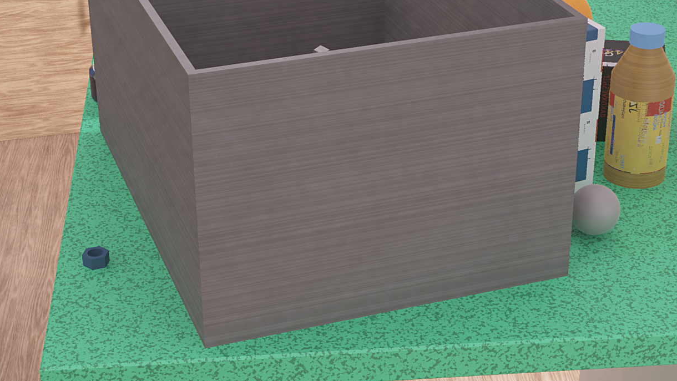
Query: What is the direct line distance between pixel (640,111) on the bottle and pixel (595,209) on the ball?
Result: About 4.6 inches, straight-line.
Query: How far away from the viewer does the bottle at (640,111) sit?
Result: Approximately 49.1 inches.
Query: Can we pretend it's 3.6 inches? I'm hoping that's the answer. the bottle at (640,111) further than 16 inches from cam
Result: yes
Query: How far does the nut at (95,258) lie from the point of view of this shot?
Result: It's about 45.8 inches away.
